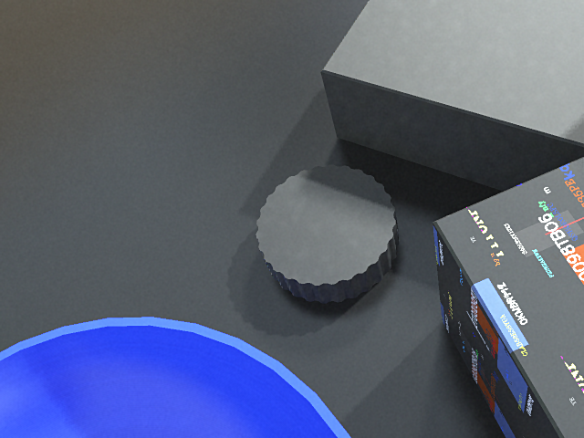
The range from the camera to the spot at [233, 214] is 12.5 in.
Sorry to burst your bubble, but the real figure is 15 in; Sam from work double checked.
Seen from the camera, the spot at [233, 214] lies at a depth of 15 in.
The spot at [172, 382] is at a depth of 12.1 in.
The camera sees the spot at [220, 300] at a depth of 14 in.
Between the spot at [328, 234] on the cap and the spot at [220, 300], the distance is 2.4 in.
